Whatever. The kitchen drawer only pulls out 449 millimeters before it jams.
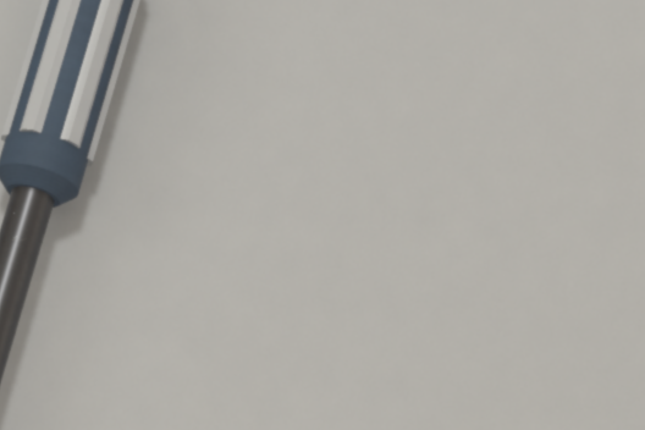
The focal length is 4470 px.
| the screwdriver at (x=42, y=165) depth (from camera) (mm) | 866 |
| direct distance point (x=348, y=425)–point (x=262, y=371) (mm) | 20 |
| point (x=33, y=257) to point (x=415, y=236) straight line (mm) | 76 |
